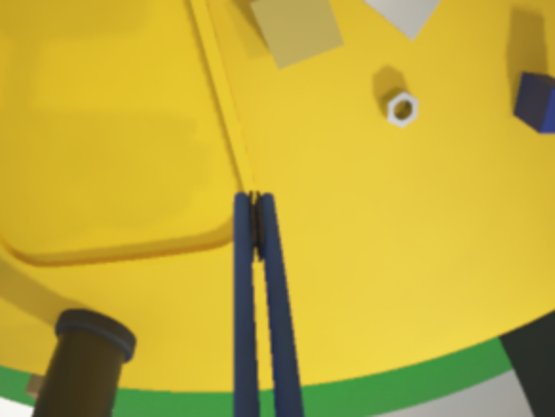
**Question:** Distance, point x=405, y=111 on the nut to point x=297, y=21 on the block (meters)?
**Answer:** 0.095 m

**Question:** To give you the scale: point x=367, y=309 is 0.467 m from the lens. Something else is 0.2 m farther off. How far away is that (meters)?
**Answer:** 0.667 m

